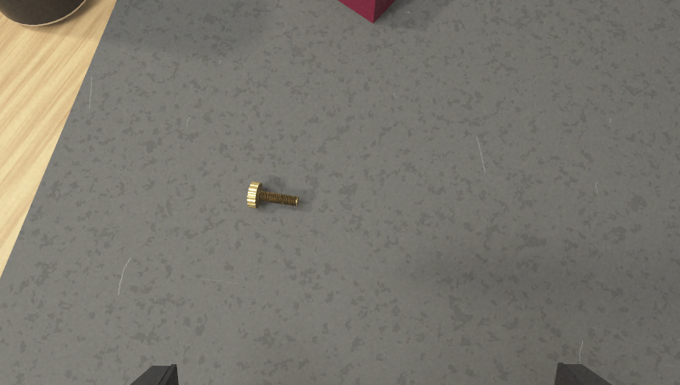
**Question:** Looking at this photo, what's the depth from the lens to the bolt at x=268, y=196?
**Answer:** ~18.3 centimetres

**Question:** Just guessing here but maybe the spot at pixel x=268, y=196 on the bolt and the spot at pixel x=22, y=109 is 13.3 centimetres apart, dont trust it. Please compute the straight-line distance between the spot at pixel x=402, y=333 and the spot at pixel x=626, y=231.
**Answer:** ~11.2 centimetres

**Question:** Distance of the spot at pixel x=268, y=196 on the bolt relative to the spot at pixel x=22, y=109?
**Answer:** ~13.8 centimetres

